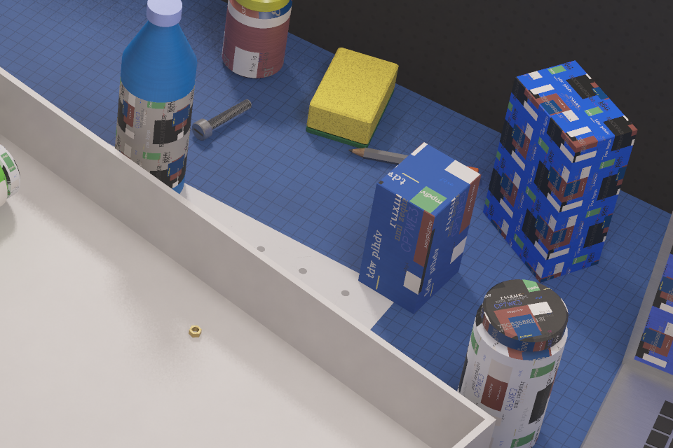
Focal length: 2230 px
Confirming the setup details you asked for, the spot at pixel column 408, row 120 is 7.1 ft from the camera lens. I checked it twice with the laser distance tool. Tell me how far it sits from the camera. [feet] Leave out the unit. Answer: 7.1
